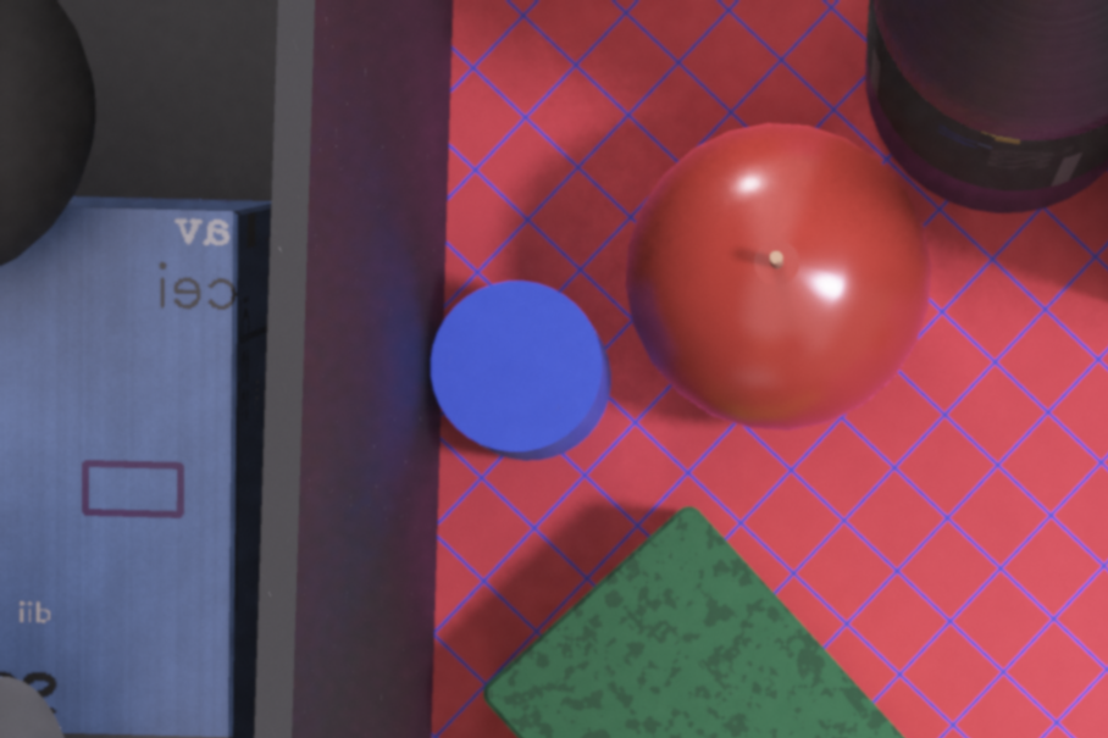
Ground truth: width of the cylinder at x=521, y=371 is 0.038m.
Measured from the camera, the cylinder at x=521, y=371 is 0.796m away.
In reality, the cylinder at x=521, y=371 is 0.038m wide.
